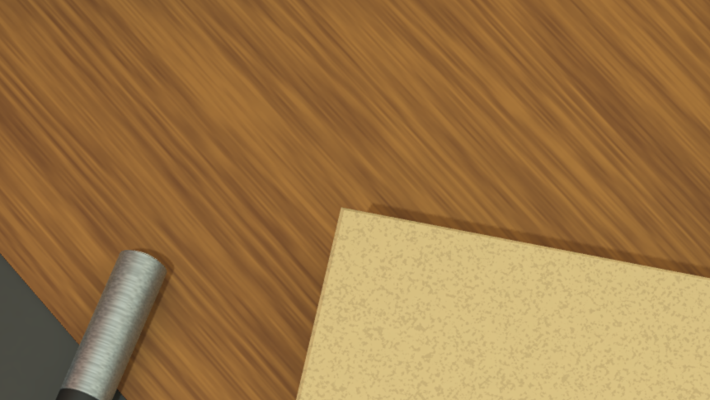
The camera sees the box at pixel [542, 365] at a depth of 70 cm.
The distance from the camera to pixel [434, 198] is 74 cm.
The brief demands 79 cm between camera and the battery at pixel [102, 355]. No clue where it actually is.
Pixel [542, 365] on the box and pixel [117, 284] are 9 cm apart.
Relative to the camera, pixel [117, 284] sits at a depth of 72 cm.
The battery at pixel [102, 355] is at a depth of 72 cm.
